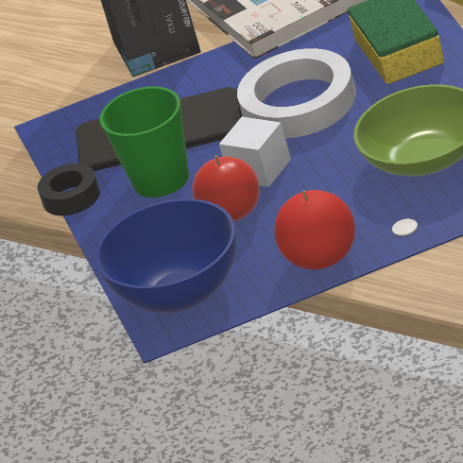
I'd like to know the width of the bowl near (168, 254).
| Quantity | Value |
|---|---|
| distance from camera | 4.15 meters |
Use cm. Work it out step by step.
Distance = 415.0 cm (from the question)
Edge pixels: (101, 273), (235, 240)
Size in the image = sqrt((235 - 101)**2 + (273 - 240)**2) = 138 px
Focal length ~ 3560 px
True size = distance * size in the image / focal length = 415.0 * 138 / 3560 = 16.1 cm
